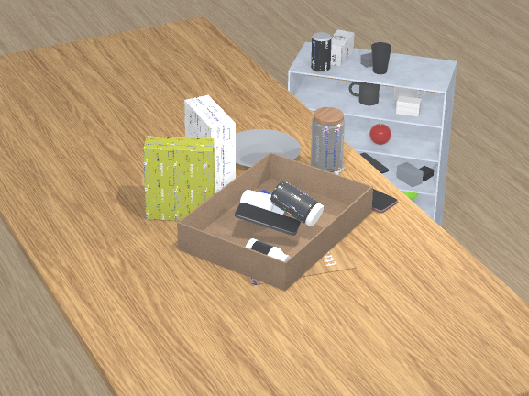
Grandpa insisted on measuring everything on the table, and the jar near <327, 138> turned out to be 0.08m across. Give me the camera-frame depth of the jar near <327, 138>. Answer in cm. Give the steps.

Real size: about 8.0 cm (given)
Edges: (312, 138), (343, 140)
Apparent size = sqrt((343 - 312)^2 + (140 - 138)^2) = 31 px
Focal length: about 1370 px
Depth = focal length * real size / apparent size = 1370 * 8.0 / 31 = 353.5 cm
